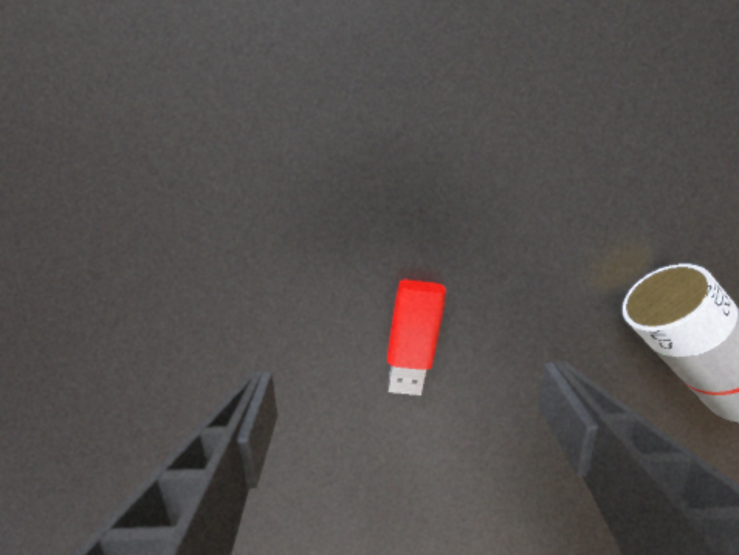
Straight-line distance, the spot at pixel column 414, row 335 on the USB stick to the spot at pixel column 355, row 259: 32 millimetres.
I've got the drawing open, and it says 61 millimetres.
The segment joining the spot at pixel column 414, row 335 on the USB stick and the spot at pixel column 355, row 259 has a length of 61 millimetres.
